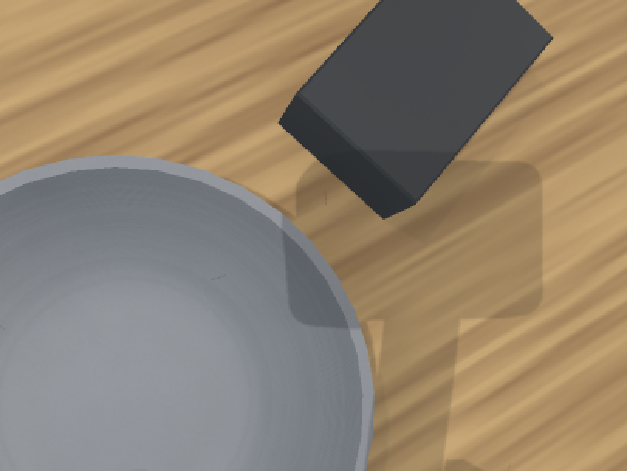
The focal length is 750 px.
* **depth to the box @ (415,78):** 8 inches.
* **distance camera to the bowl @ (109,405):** 8 inches.
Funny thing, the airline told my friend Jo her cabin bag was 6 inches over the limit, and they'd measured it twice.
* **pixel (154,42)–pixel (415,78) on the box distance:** 3 inches.
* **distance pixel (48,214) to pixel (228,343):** 2 inches.
